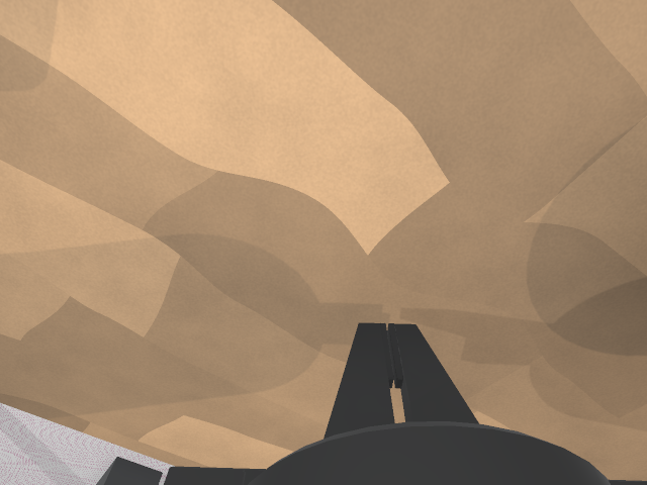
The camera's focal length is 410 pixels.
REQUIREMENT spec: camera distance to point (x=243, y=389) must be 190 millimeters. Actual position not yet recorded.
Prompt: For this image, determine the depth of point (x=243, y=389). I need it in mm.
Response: Approximately 156 millimeters

